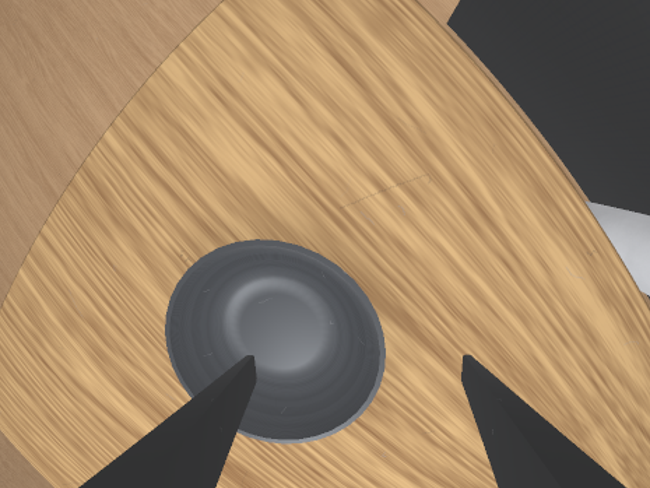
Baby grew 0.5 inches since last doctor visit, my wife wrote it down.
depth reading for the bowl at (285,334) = 9.3 inches.
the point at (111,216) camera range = 9.4 inches.
